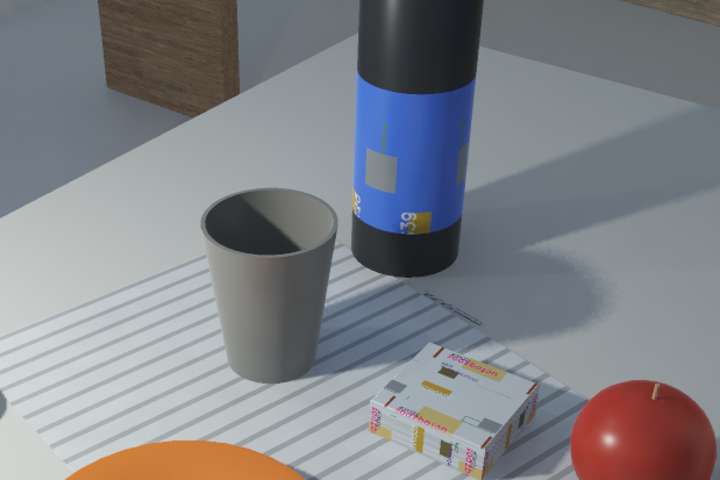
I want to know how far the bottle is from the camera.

~795 mm

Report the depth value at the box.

~723 mm

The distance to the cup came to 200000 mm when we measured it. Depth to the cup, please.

That 200000 mm doesn't fit this picture. I'd estimate 730 mm.

